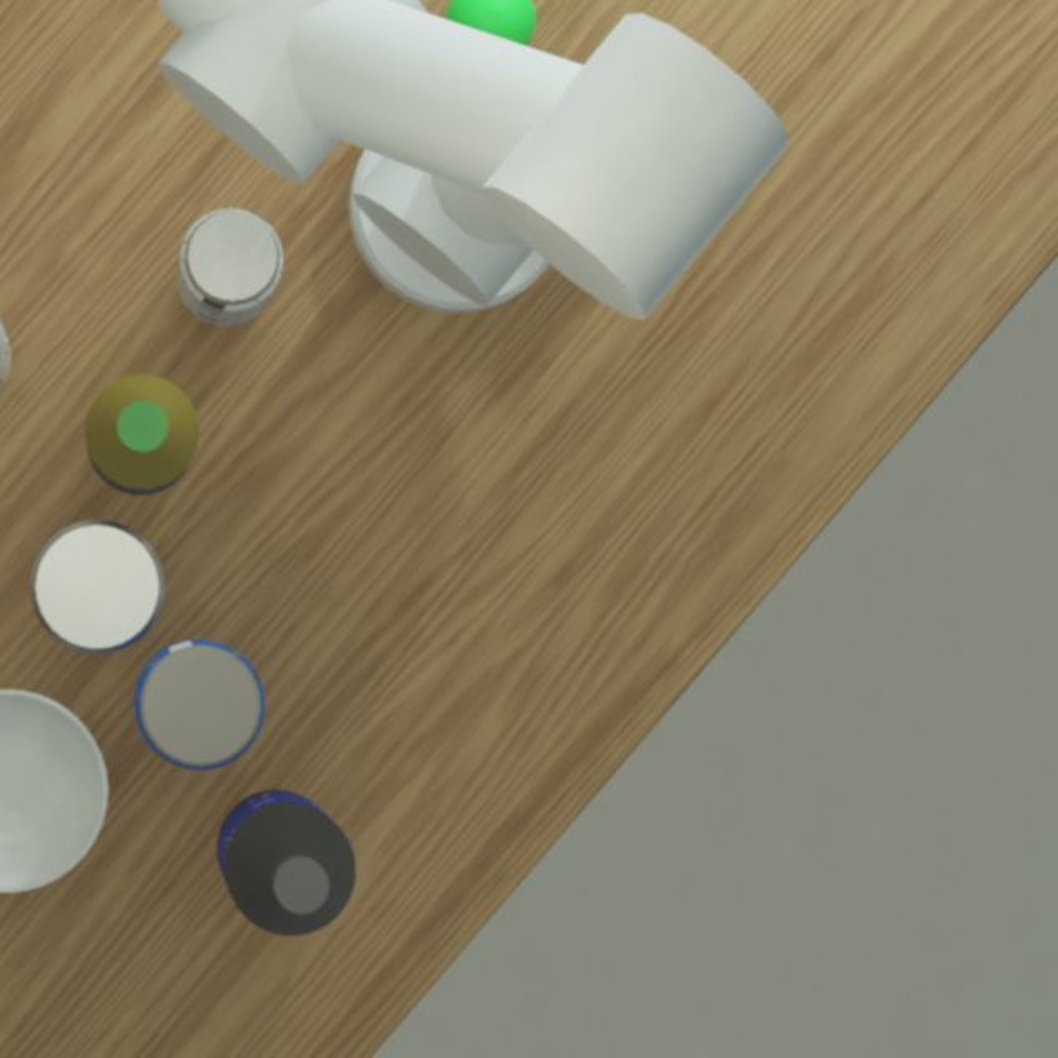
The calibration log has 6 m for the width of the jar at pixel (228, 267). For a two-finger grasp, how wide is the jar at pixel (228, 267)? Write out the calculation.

6 m can't be right, so I'll go by the picture.
Distance from the camera: about 201.5 cm
Endpoints: (181, 255), (277, 279)
Apparent size = sqrt((277 - 181)^2 + (279 - 255)^2) = 99 px
Focal length: about 3340 px
Real size = distance from the camera * apparent size / focal length = 201.5 * 99 / 3340 = 6.0 cm
